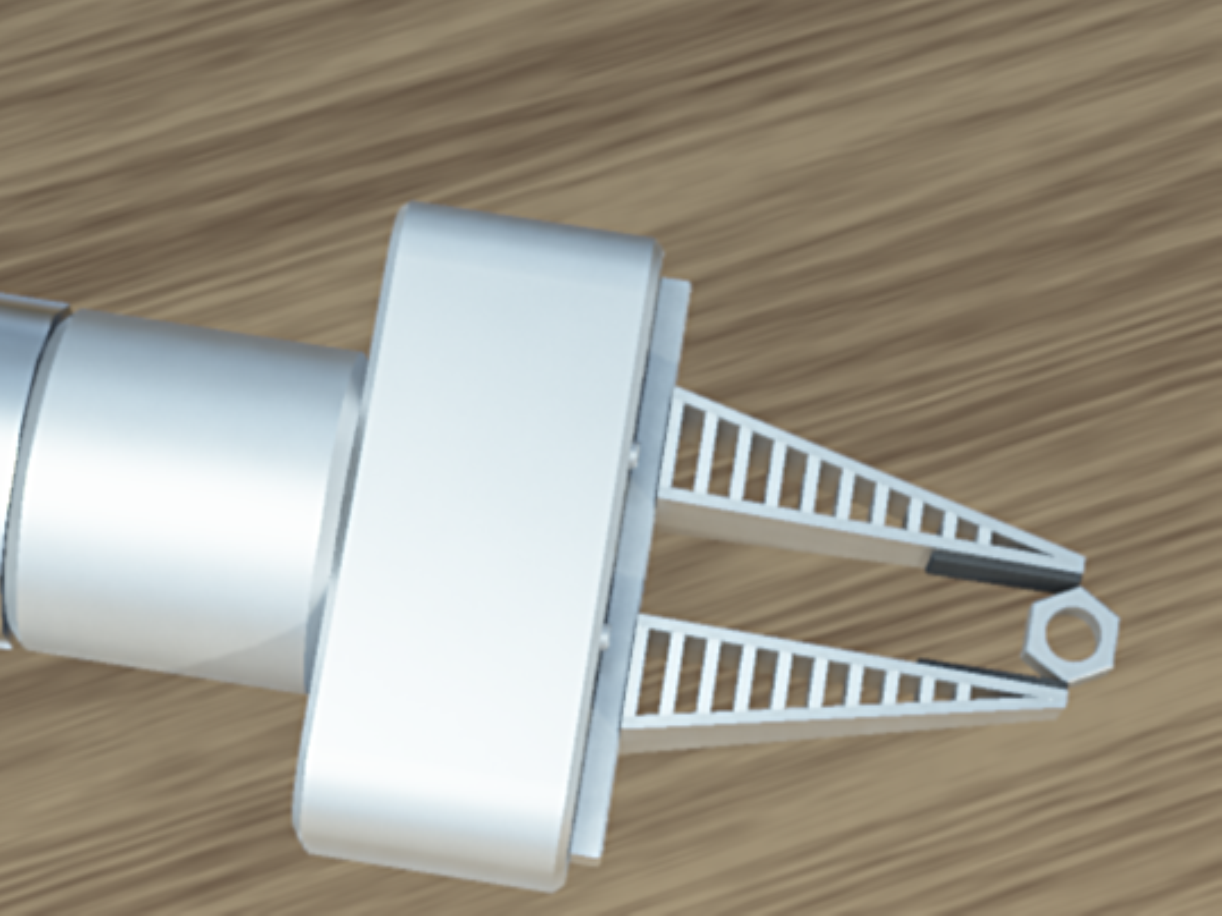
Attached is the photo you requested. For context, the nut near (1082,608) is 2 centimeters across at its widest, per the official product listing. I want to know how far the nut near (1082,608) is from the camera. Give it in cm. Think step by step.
True span ≈ 2.0 cm, as given
Edge pixels: (1025, 629), (1115, 643)
Span in pixels = √((1115 - 1025)² + (643 - 629)²) = 91 px
Focal length ≈ 3920 px
Depth = focal length × true span / span in pixels = 3920 × 2.0 / 91 = 86.2 cm
